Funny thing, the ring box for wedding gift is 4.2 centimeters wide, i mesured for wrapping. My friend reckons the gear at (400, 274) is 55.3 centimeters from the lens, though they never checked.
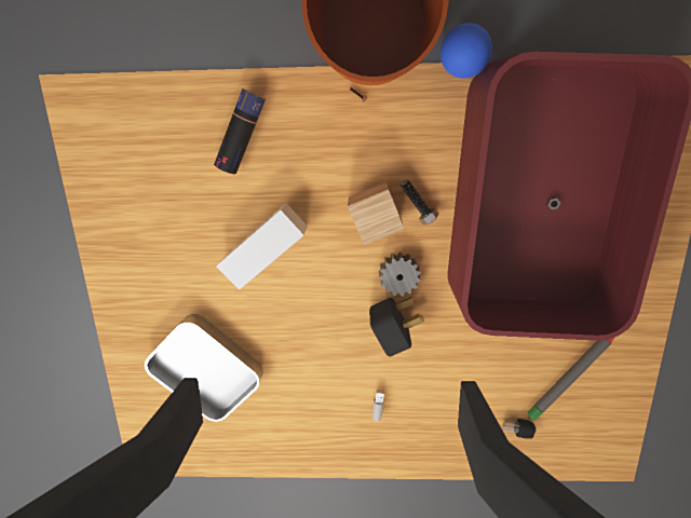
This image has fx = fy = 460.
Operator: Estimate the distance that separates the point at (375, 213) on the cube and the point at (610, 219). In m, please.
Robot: They're about 0.217 m apart.
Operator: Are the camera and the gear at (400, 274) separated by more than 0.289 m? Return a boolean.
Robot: true
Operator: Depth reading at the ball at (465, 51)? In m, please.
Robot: Around 0.347 m.
